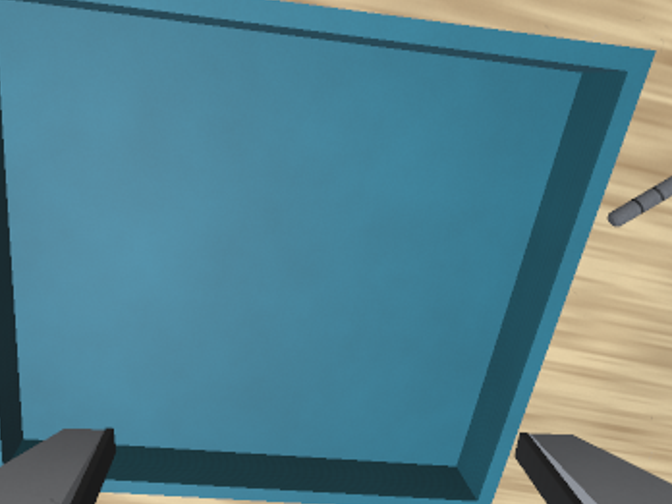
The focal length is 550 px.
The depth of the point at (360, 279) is 8 inches.
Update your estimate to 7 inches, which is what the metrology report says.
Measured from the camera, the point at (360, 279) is 7 inches away.
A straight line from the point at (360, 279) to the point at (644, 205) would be 3 inches long.
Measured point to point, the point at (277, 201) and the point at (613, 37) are 4 inches apart.
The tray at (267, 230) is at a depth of 7 inches.
